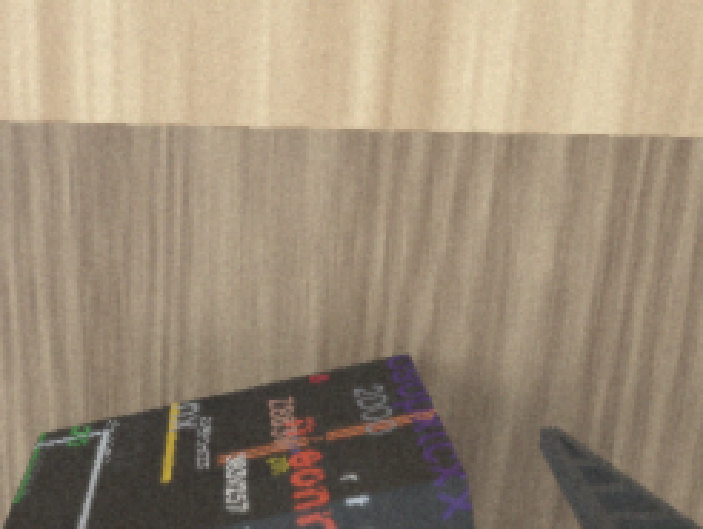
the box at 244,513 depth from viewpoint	164 millimetres.
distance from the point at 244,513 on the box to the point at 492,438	81 millimetres.
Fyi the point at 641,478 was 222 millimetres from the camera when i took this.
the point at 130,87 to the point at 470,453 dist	111 millimetres.
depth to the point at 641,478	222 millimetres.
